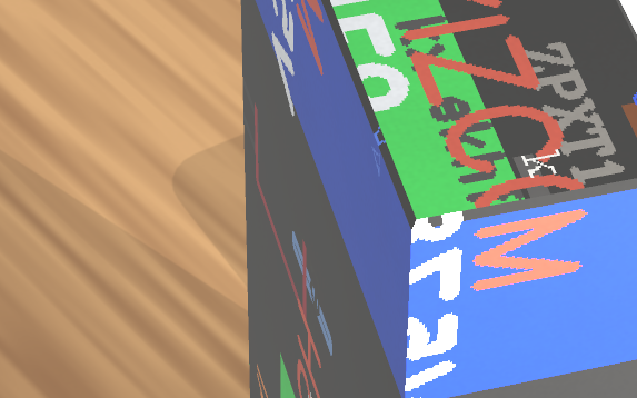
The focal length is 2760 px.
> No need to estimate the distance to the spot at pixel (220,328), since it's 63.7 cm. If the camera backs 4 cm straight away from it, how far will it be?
67.7 cm.
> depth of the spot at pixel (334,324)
~47.1 cm.
